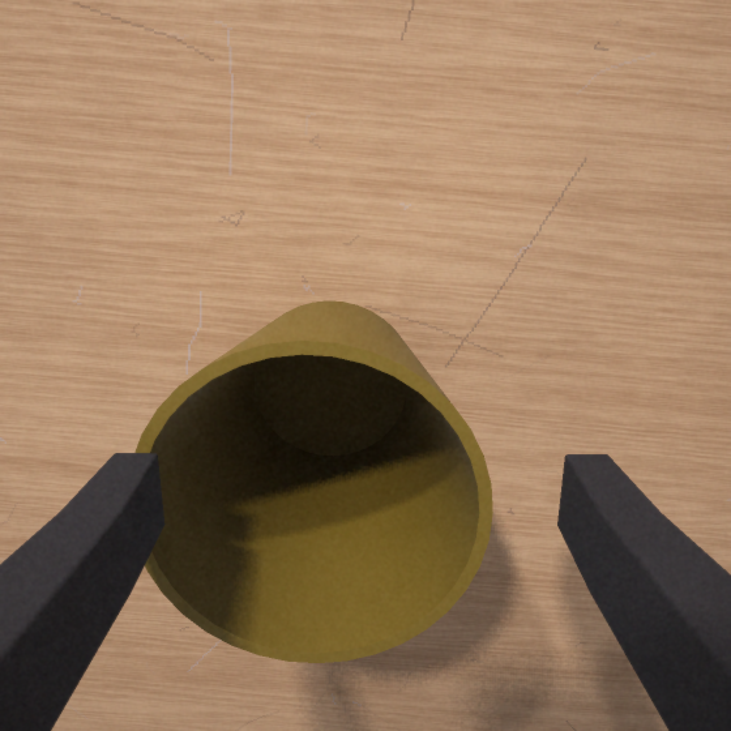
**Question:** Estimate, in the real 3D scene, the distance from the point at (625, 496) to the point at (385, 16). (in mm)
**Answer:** 148 mm

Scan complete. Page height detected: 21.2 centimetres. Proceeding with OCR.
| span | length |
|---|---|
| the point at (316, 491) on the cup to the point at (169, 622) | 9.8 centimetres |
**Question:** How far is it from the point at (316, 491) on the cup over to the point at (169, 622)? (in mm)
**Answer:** 98 mm

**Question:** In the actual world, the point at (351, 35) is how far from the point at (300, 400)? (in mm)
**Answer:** 116 mm

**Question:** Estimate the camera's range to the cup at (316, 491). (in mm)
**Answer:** 229 mm

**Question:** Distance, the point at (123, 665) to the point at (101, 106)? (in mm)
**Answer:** 213 mm

